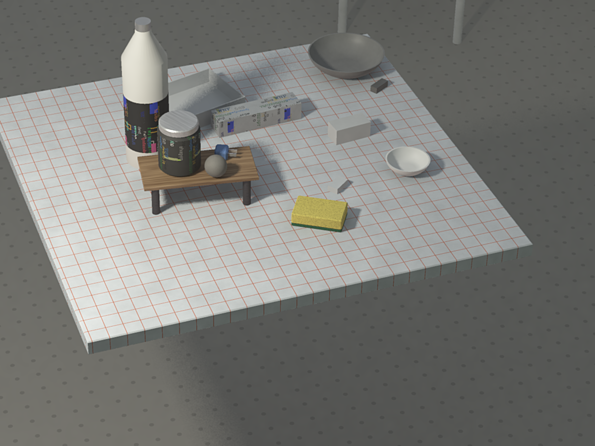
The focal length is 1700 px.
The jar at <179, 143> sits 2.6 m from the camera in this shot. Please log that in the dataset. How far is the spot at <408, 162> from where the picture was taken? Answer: 2.8 m.
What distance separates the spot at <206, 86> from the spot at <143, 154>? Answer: 0.3 m.
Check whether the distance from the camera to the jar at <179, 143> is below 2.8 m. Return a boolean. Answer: True
